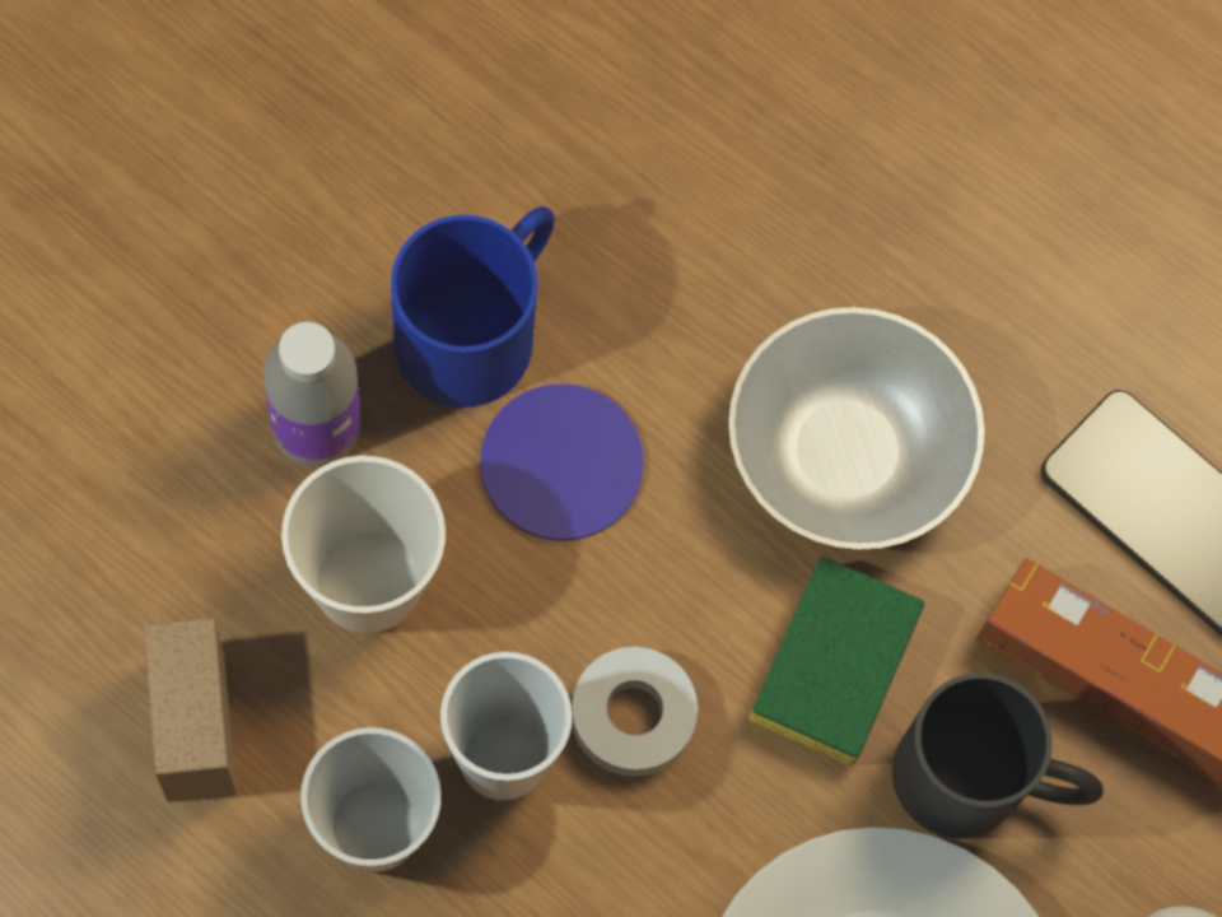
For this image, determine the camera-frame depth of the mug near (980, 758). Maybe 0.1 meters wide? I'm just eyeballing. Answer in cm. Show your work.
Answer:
True size ≈ 9.1 cm
Opposite edges: (892, 777), (1050, 732)
Size in pixels = √((1050 - 892)² + (777 - 732)²) = 164 px
Focal length ≈ 3060 px
Distance = focal length × true size / size in pixels = 3060 × 9.1 / 164 = 169.8 cm
